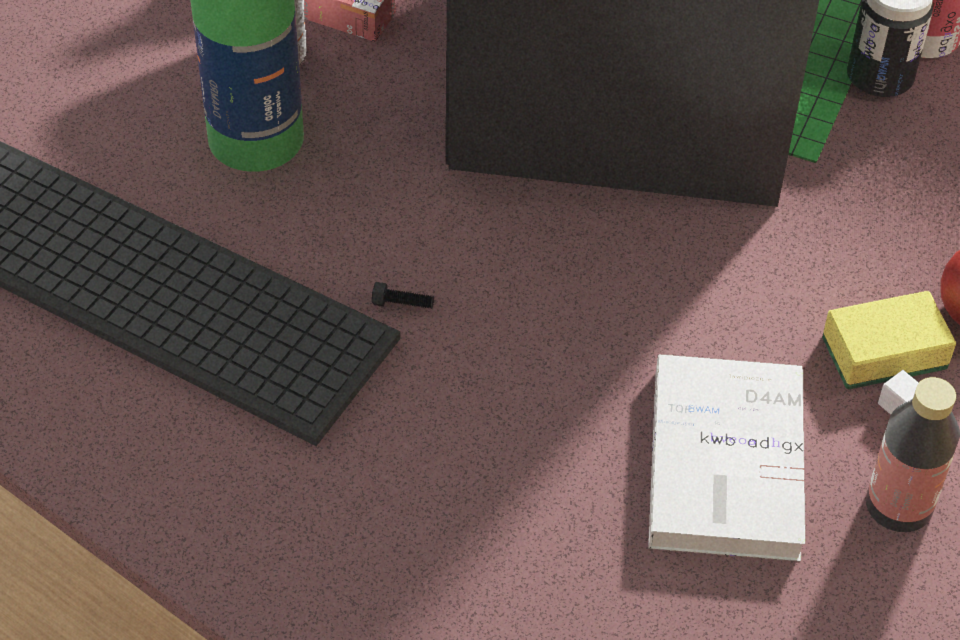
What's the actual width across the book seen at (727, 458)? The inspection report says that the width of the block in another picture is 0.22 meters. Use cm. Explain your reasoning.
Depth ≈ 160.3 cm
Endpoints: (652, 454), (803, 461)
Size in pixels = √((803 - 652)² + (461 - 454)²) = 151 px
Focal length ≈ 2010 px
Physical size = depth × size in pixels / focal length = 160.3 × 151 / 2010 = 12.0 cm
